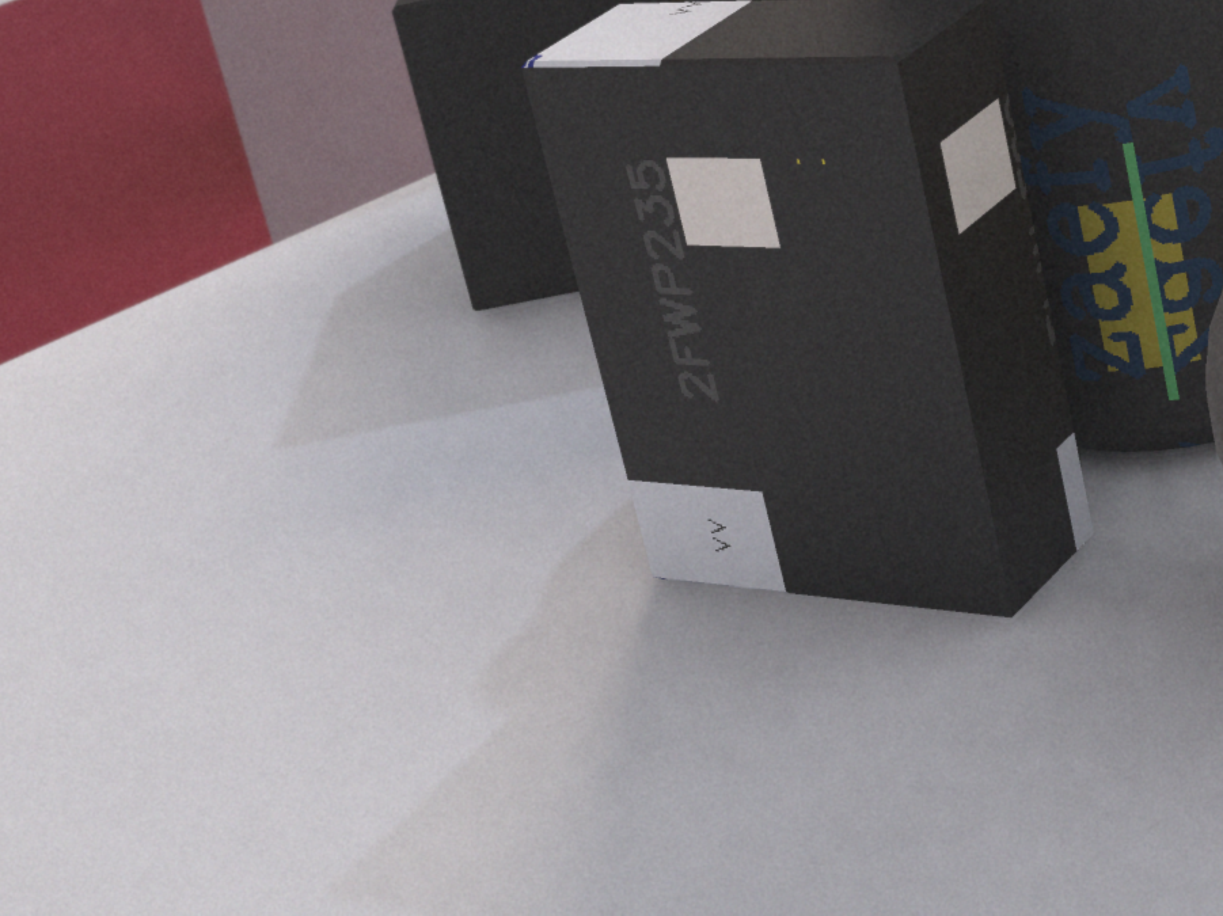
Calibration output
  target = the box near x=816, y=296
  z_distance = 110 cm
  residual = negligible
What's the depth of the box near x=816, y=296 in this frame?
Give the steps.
Depth ≈ 110.0 cm (as stated)
No estimate is needed, so the answer is 110.0 cm.
